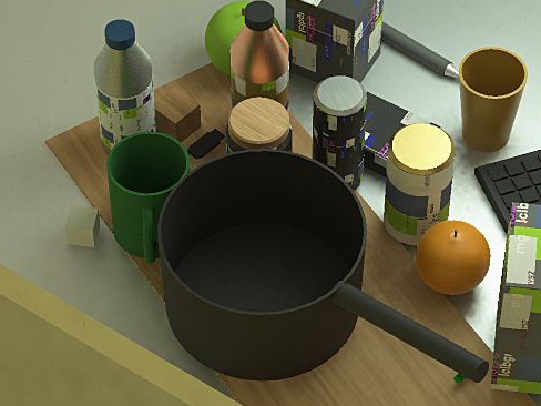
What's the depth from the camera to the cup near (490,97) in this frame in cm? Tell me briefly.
Around 221 centimetres.

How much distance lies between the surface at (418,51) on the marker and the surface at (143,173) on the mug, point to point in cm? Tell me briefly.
approx 35 centimetres

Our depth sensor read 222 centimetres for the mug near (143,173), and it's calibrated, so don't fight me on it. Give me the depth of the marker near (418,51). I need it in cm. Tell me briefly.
236 centimetres.

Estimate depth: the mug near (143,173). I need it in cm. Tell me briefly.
222 centimetres.

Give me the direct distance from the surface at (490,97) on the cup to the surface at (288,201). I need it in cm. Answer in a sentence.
I get 23 centimetres.

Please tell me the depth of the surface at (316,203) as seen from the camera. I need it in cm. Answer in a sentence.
The camera is 218 centimetres from the surface at (316,203).

